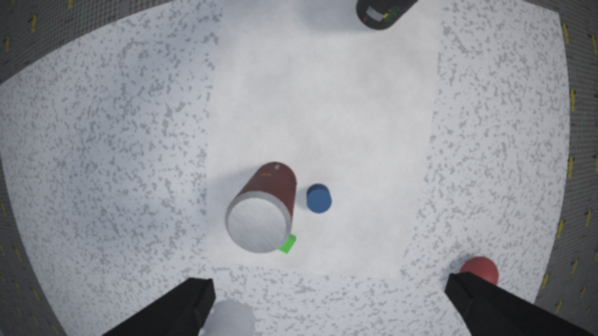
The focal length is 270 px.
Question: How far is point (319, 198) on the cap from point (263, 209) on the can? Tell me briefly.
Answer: Somewhere around 11.9 centimetres.

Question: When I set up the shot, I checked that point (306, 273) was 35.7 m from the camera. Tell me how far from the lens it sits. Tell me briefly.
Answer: It looks closer to 35.7 centimetres, so I'd double-check that 35.7 m.

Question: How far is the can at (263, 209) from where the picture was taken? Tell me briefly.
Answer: Close to 19.7 centimetres.

